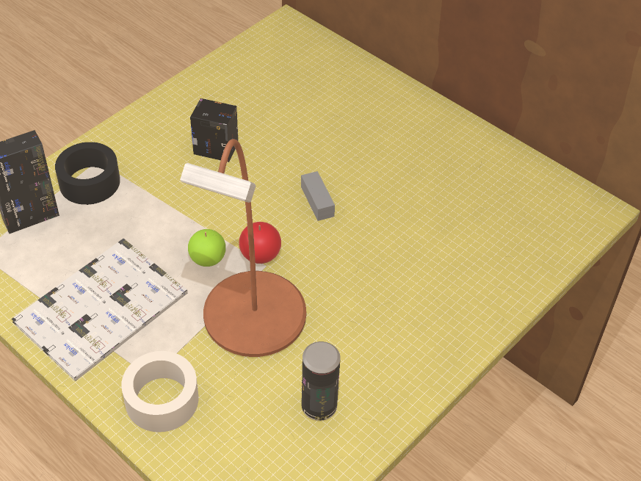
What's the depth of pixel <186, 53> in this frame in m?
3.06
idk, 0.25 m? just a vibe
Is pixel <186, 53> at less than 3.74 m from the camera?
Yes
